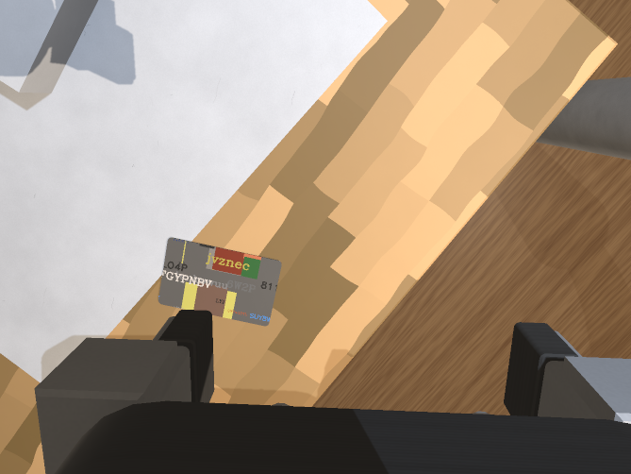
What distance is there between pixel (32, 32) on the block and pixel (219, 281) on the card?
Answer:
Close to 20 centimeters.
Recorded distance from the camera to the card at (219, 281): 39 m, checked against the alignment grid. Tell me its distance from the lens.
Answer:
It looks closer to 38.8 centimeters, so I'd double-check that 39 m.
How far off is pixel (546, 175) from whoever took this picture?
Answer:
Maybe 127.2 centimeters.
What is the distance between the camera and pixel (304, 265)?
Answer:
That's 38.6 centimeters.
